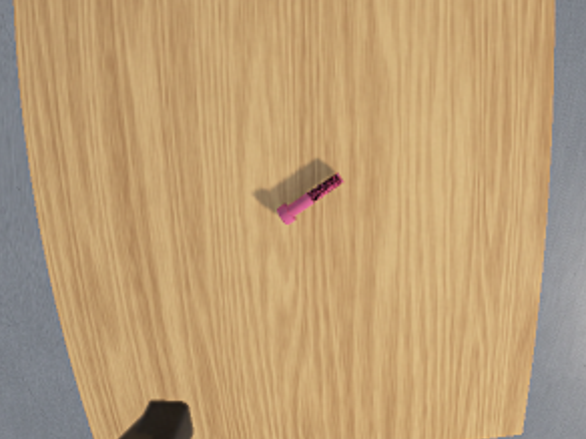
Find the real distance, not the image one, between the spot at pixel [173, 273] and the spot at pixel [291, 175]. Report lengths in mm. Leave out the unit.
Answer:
103
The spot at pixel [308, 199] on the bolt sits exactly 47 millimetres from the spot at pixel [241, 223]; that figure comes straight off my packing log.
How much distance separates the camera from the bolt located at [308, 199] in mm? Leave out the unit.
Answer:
343
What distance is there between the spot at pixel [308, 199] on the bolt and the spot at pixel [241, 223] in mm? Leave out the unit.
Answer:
47
